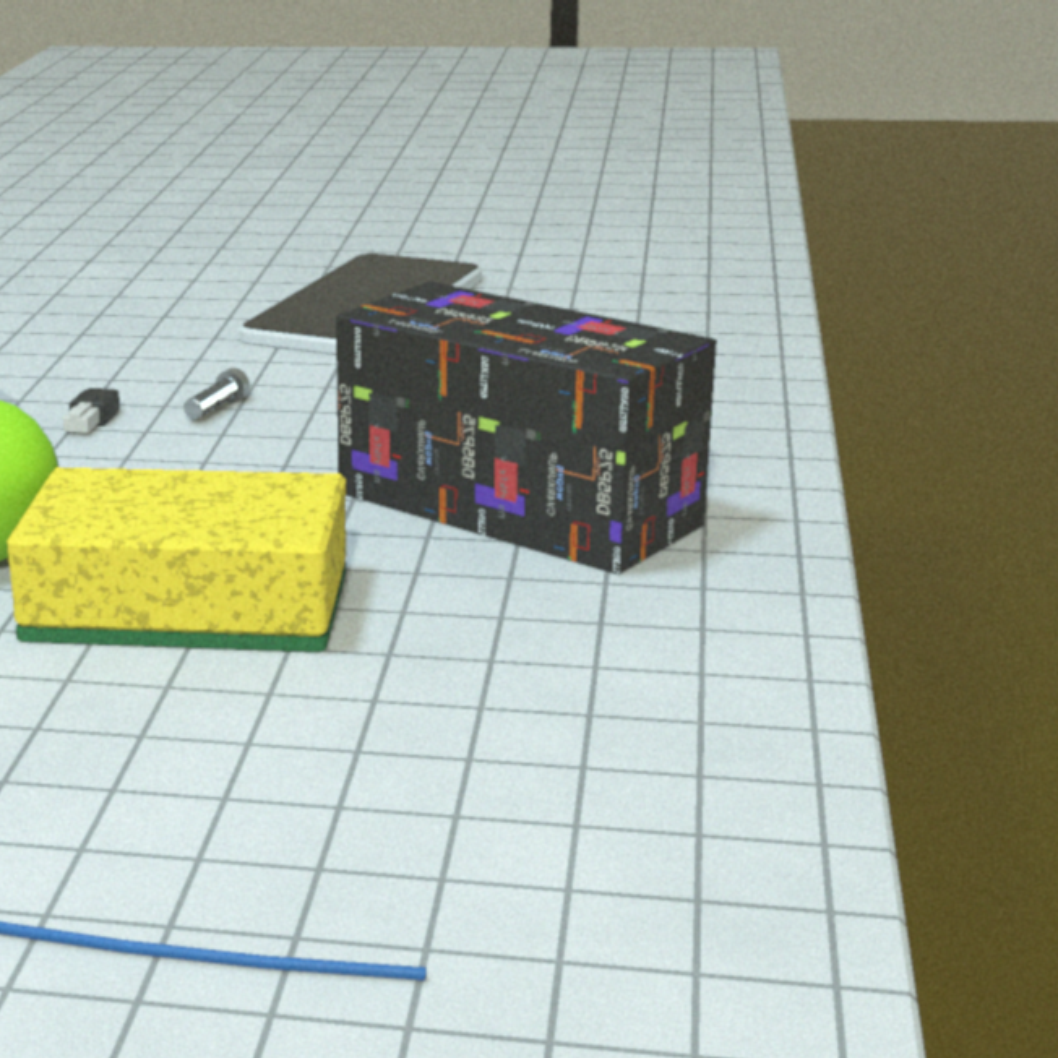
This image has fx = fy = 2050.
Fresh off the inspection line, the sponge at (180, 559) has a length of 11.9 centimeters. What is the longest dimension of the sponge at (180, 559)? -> 11.9 centimeters.
